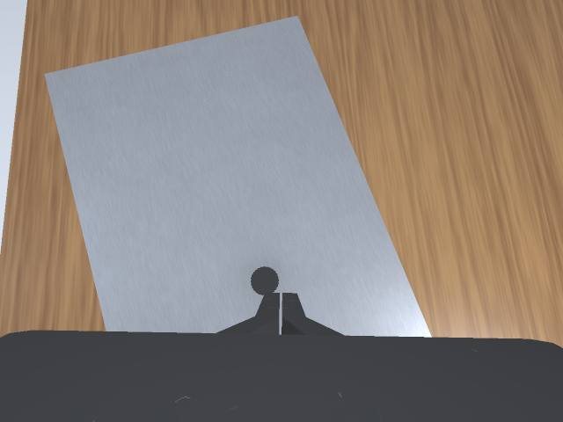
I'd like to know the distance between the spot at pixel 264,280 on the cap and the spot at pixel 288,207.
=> 10.5 cm
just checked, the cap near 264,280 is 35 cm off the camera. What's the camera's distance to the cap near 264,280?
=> 35 cm
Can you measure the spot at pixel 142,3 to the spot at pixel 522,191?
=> 64.6 cm
